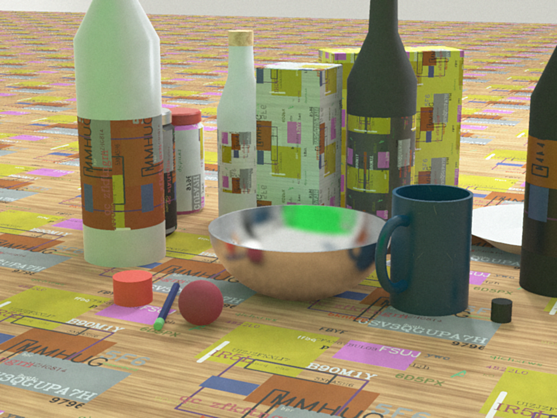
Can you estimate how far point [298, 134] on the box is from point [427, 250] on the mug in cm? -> Estimated: 22.5 centimeters.
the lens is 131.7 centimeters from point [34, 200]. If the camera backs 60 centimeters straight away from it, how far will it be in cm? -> Going by the figure you gave, it's 191.7 centimeters.
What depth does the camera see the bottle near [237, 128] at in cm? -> It's 115.9 centimeters away.
